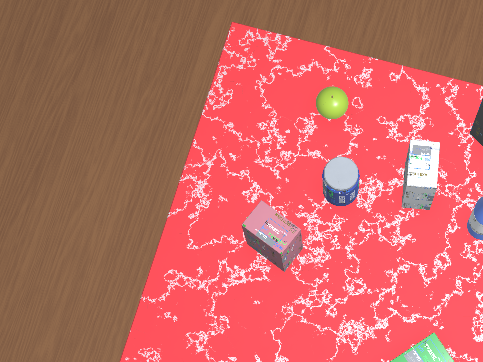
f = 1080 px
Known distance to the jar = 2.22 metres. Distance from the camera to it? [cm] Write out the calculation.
Depth ≈ 222.0 cm (given)
No estimate is needed, so the answer is 222.0 cm.
